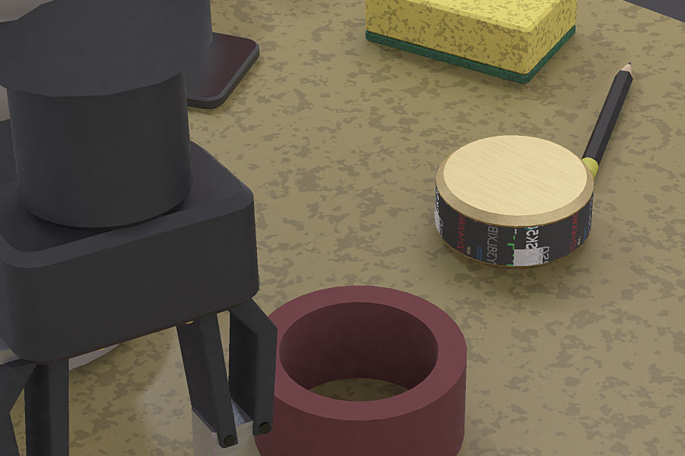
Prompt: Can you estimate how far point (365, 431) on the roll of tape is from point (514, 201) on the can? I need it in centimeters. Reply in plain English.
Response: The 3D distance between point (514, 201) on the can and point (365, 431) on the roll of tape comes to 20.9 cm.

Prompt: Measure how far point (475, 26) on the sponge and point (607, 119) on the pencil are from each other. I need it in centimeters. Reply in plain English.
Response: Going straight from point (475, 26) on the sponge to point (607, 119) on the pencil covers 10.4 cm.

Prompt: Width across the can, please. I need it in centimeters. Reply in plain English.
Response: The true width of the can is 8.3 cm.

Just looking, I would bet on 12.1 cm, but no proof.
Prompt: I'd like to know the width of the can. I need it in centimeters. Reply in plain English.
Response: The can measures 8.3 cm across.

